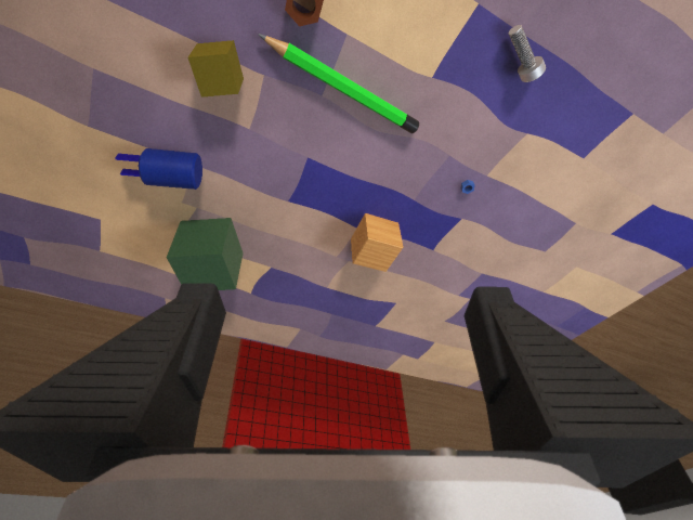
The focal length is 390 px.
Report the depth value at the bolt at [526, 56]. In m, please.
around 0.239 m
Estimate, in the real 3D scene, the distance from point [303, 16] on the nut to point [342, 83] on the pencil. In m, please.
around 0.043 m
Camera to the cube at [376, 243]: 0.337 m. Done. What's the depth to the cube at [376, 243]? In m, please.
0.337 m
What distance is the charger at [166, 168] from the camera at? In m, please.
around 0.286 m
